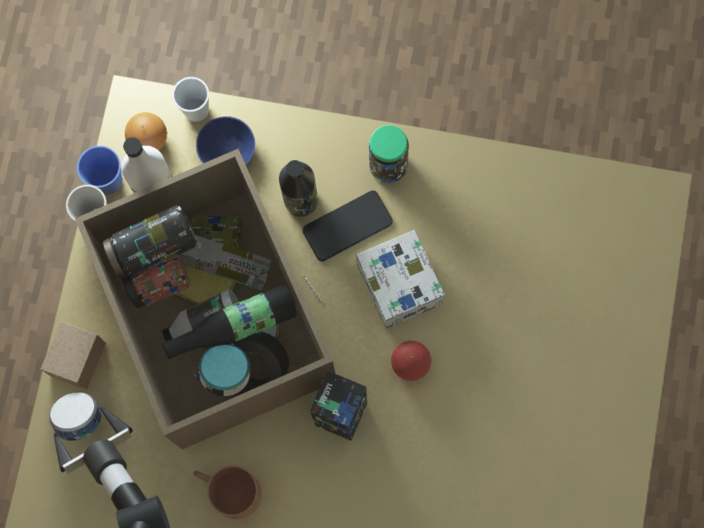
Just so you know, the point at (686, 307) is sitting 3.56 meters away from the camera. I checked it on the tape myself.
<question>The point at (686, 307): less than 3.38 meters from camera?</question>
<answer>No</answer>
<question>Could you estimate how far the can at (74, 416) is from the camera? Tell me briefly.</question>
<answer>2.7 meters from the camera.</answer>
